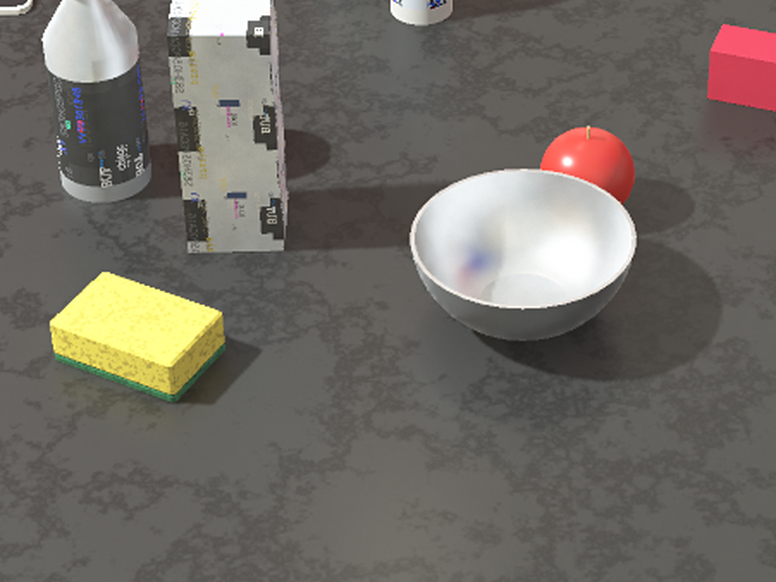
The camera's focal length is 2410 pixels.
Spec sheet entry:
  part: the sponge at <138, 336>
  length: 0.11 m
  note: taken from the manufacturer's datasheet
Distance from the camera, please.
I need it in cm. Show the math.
True span = 11.0 cm (given)
Edge pixels: (62, 310), (211, 362)
Span in the image = √((211 - 62)² + (362 - 310)²) = 158 px
Depth = focal length × true span / span in the image = 2410 × 11.0 / 158 = 167.8 cm
